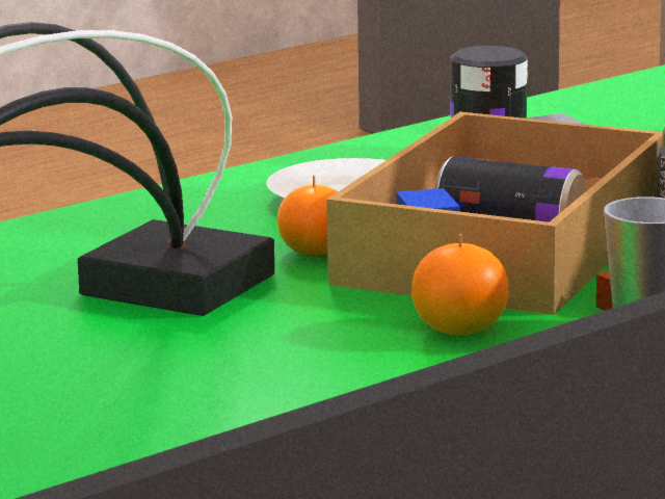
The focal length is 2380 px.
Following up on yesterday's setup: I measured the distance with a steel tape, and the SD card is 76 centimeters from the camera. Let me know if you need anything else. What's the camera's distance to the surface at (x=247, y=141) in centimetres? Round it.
470 centimeters
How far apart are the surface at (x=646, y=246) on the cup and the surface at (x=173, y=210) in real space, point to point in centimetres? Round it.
39 centimeters
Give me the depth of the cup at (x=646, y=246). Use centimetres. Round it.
183 centimeters
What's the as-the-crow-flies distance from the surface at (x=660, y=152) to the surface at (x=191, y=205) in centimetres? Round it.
44 centimeters
